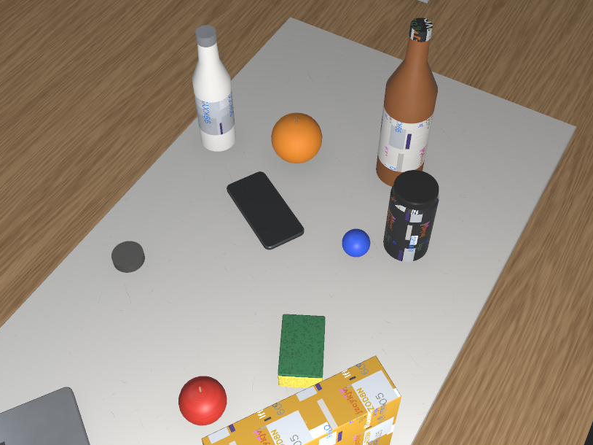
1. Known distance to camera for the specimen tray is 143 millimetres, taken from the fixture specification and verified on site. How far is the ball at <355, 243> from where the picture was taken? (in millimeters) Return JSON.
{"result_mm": 1153}
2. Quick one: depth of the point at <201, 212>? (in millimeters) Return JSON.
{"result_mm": 1236}
